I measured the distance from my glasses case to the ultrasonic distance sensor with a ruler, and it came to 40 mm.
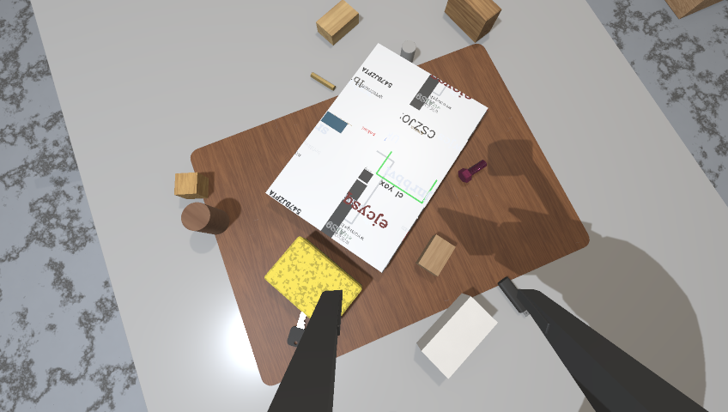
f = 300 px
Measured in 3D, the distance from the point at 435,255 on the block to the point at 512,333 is 126 mm.
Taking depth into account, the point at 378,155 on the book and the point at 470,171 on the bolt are 115 mm apart.
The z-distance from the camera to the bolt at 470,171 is 360 mm.
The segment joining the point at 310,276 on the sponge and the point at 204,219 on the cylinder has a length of 128 mm.
